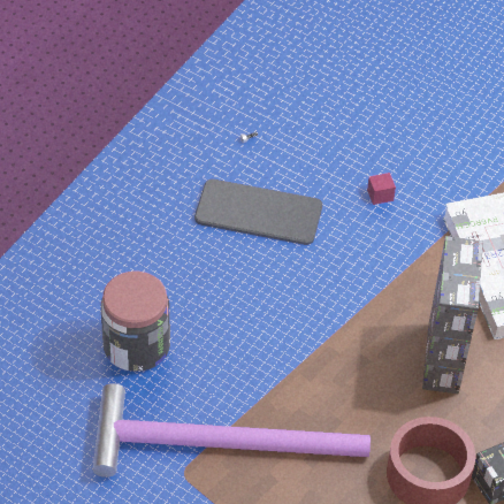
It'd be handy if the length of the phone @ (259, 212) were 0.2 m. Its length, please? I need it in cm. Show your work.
Depth ≈ 216.2 cm
Edge pixels: (200, 200), (317, 222)
Size in pixels = √((317 − 200)² + (222 − 200)²) = 119 px
Focal length ≈ 1710 px
Actual size = depth × size in pixels / focal length = 216.2 × 119 / 1710 = 15.0 cm
